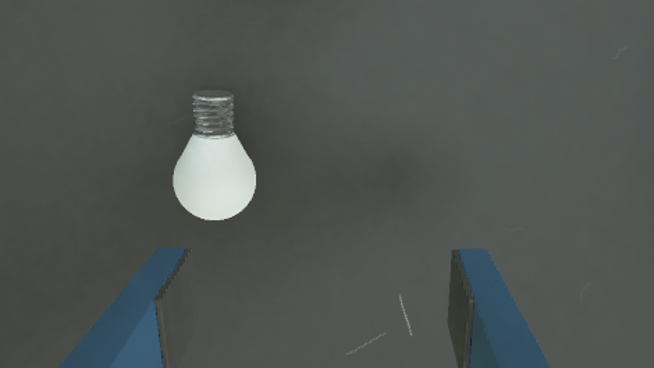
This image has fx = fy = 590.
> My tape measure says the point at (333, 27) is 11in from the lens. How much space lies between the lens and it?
11in
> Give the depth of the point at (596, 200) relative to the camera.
11.8in
